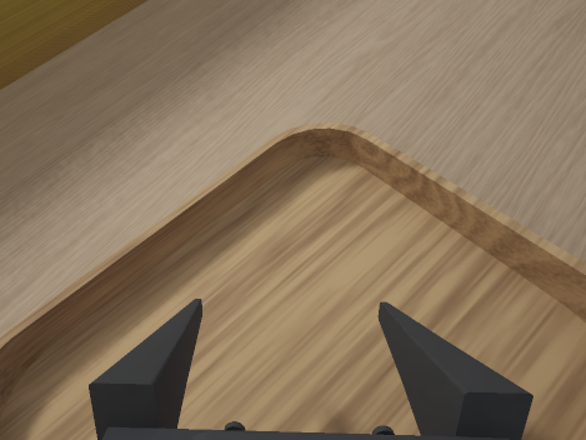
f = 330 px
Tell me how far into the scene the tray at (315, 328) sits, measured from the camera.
approximately 0.193m
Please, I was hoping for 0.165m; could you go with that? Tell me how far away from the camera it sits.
approximately 0.193m
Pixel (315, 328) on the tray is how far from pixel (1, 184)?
approximately 0.301m
